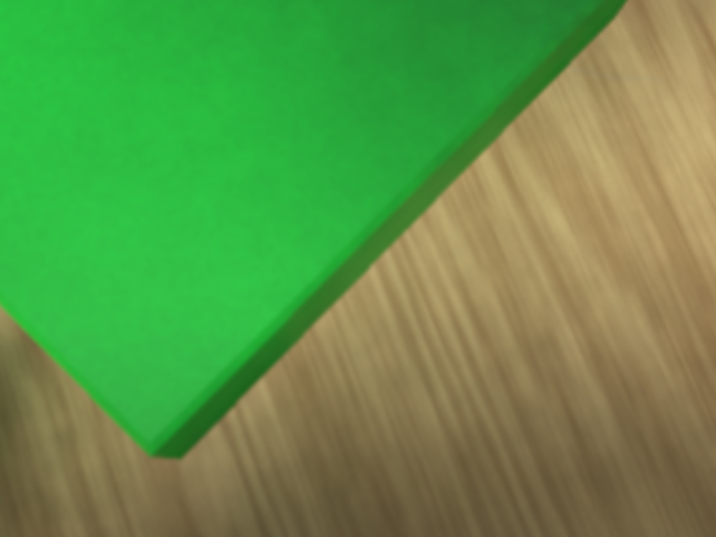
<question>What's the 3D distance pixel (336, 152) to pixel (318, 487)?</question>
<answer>about 0.042 meters</answer>
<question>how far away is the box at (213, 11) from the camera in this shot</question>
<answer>about 0.105 meters</answer>
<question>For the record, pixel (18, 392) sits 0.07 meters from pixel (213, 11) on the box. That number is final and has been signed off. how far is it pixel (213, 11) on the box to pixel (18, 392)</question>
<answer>0.07 meters</answer>
